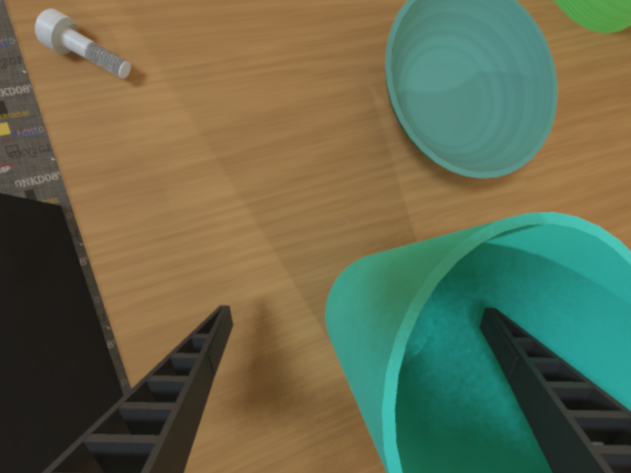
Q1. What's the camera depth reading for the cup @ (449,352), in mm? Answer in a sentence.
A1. The cup @ (449,352) is at a depth of 160 millimetres.

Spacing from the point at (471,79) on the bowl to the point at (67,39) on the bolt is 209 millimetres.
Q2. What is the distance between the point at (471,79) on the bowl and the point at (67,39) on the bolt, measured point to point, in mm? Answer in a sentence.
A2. Measured in 3D, the distance from the point at (471,79) on the bowl to the point at (67,39) on the bolt is 209 millimetres.

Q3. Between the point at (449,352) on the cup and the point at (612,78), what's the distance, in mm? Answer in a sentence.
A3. Between the point at (449,352) on the cup and the point at (612,78), the distance is 232 millimetres.

